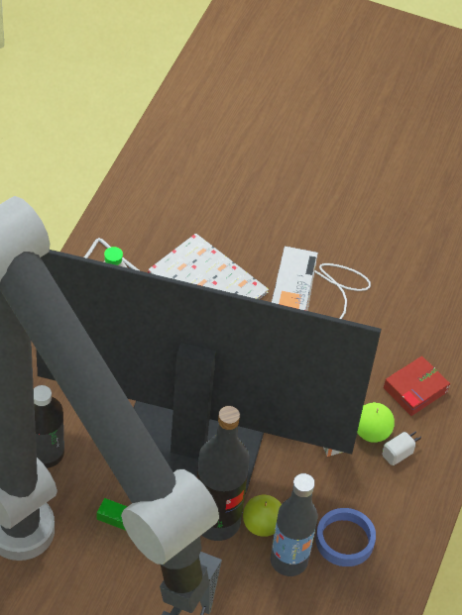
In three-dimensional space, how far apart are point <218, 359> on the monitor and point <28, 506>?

0.36 m.

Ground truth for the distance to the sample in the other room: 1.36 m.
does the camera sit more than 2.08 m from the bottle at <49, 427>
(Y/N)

Y.

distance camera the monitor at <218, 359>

2.45 m.

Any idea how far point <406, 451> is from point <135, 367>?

0.47 m.

